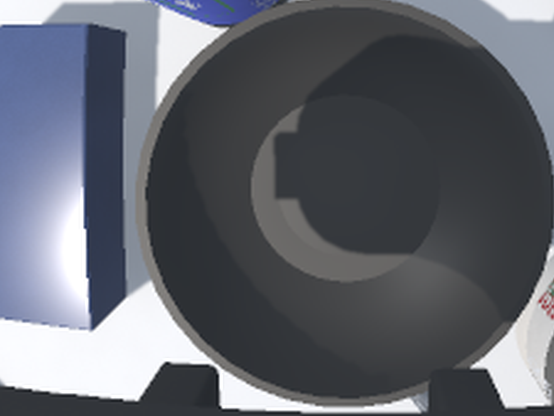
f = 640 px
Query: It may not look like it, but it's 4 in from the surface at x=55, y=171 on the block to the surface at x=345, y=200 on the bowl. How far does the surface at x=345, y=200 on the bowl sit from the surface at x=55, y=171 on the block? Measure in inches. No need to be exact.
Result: 4 in
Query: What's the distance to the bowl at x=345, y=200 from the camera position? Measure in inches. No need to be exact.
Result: 9 in
